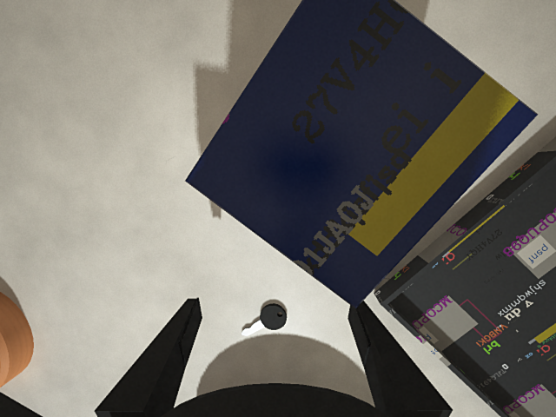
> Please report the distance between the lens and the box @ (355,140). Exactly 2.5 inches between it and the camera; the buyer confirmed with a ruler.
2.5 inches
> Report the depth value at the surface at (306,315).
6.7 inches
